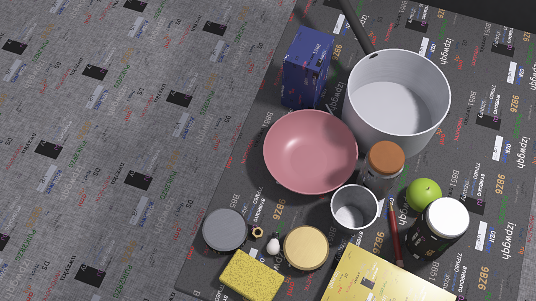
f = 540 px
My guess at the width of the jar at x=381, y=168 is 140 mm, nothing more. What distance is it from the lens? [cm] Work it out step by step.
Physical span ≈ 6.6 cm
Edges: (364, 159), (397, 178)
Apparent span = √((397 − 364)² + (178 − 159)²) = 38 px
Distance from the camera = focal length × physical span / apparent span = 540 × 6.6 / 38 = 93.8 cm
